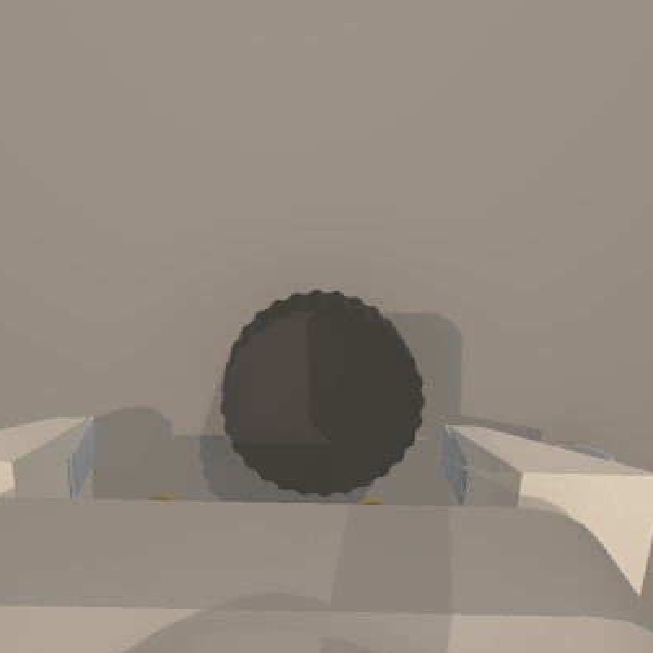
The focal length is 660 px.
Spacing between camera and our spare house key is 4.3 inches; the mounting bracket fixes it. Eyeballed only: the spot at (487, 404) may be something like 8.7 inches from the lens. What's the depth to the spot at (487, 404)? 8.3 inches.
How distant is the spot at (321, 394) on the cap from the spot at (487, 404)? 2.3 inches.
